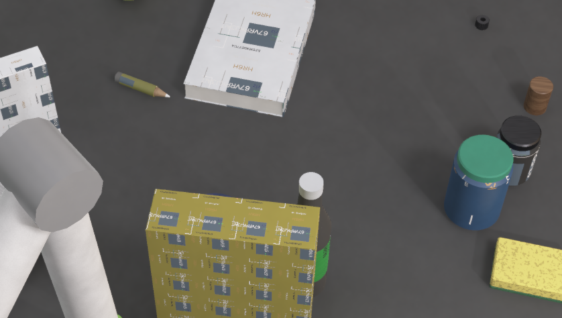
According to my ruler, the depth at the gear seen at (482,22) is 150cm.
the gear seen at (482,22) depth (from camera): 150cm
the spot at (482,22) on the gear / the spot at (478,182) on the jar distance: 33.7cm
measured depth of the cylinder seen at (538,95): 138.9cm
